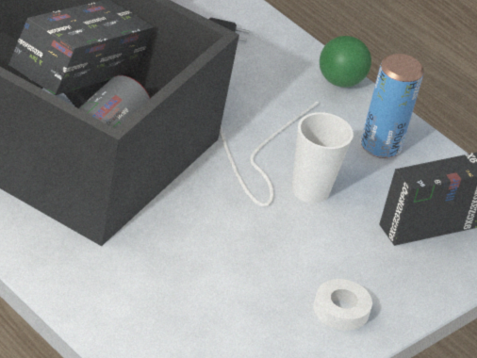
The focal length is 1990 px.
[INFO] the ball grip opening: 7cm
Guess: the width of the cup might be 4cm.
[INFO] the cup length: 11cm
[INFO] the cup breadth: 6cm
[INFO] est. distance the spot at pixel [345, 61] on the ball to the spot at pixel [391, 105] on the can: 14cm
